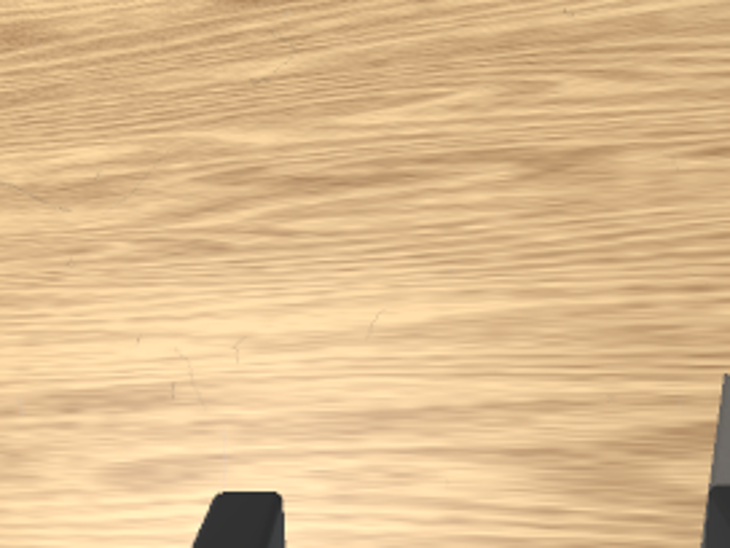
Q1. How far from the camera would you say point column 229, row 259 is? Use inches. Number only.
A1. 9.7

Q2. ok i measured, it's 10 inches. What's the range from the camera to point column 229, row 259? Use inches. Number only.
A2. 10

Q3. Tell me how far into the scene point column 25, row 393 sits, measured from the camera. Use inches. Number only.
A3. 10.2

